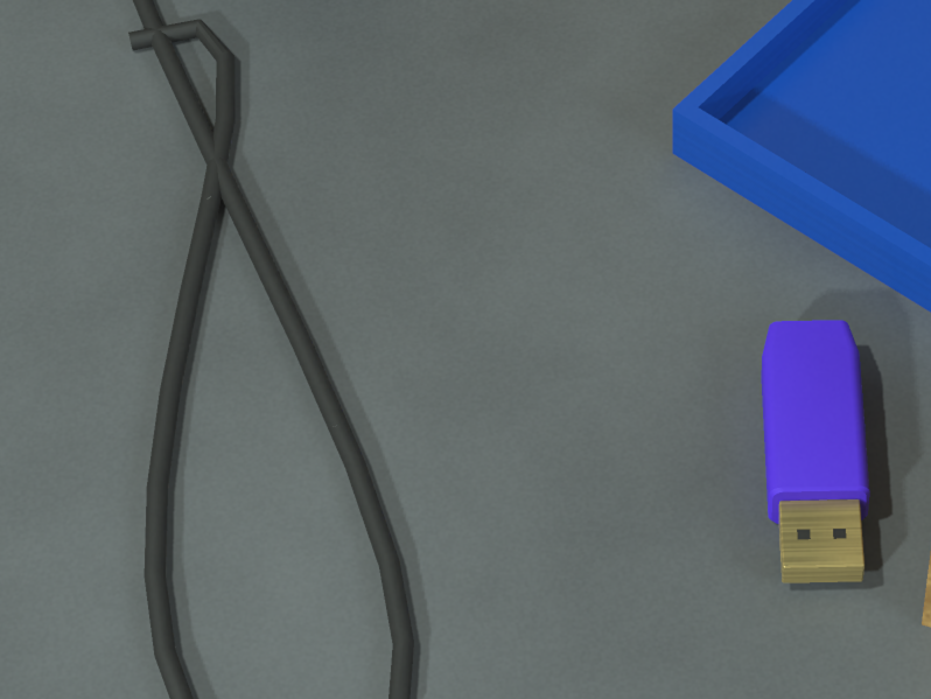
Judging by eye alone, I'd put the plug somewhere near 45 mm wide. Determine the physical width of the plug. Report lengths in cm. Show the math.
Depth ~ 43.4 cm
Edges: (766, 454), (866, 449)
Apparent size = sqrt((866 - 766)**2 + (454 - 449)**2) = 100 px
Focal length ~ 2910 px
Actual size = depth * apparent size / focal length = 43.4 * 100 / 2910 = 1.5 cm
